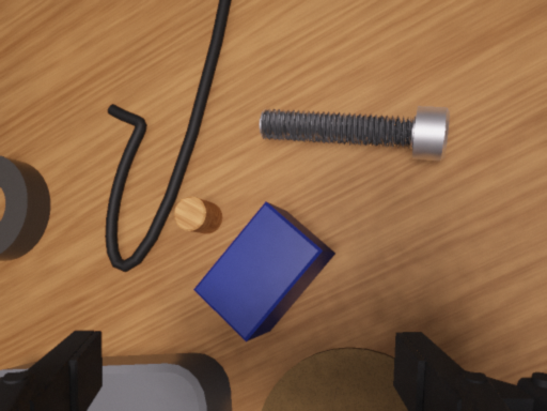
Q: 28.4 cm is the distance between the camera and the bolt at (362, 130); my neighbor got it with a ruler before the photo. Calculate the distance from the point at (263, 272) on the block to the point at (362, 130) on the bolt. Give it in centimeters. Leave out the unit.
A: 9.8
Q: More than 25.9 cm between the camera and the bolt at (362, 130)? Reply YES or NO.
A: YES
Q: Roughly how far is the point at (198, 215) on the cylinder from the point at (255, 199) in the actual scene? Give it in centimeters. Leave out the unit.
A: 4.1
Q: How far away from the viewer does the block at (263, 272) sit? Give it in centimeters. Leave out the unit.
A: 26.2
